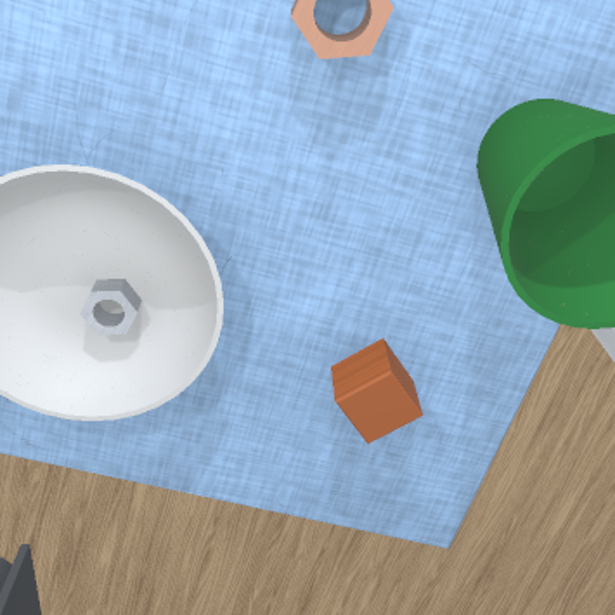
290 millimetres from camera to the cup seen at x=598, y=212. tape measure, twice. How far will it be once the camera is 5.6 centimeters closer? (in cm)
23.4 centimeters
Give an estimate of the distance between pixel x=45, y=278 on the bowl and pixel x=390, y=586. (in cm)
approximately 127.4 centimeters
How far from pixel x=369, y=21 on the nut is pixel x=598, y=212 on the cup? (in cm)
approximately 11.5 centimeters
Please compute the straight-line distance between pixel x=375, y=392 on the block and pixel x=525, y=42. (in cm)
approximately 15.2 centimeters
